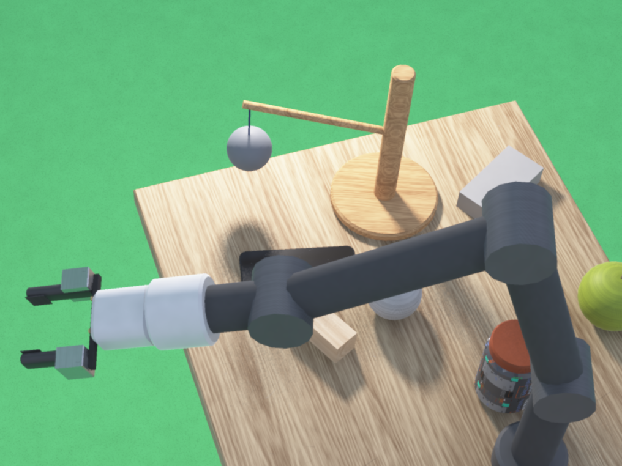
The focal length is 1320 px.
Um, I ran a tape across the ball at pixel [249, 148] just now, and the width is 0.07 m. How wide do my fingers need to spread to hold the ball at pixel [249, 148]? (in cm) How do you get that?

True span ≈ 7.0 cm (from the question)
There's nothing to calculate: the width is 7.0 cm.
